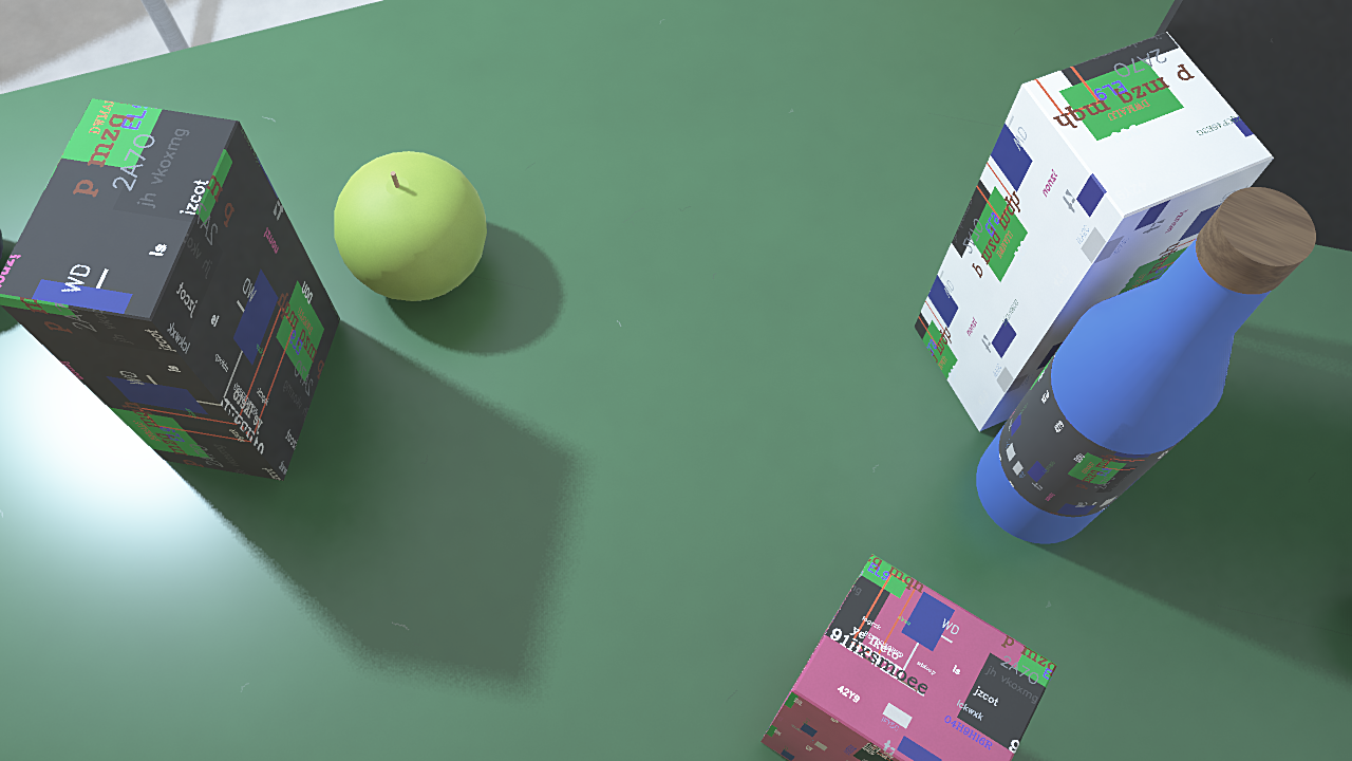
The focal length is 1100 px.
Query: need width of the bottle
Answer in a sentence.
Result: The width across the bottle works out to 5.8 cm.
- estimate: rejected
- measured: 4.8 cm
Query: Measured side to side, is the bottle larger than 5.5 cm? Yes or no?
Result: No.
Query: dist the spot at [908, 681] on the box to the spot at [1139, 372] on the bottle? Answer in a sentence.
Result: Taking depth into account, the spot at [908, 681] on the box and the spot at [1139, 372] on the bottle are 11.7 cm apart.
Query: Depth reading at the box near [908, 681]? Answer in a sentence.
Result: The z-distance from the camera to the box near [908, 681] is 32.3 cm.
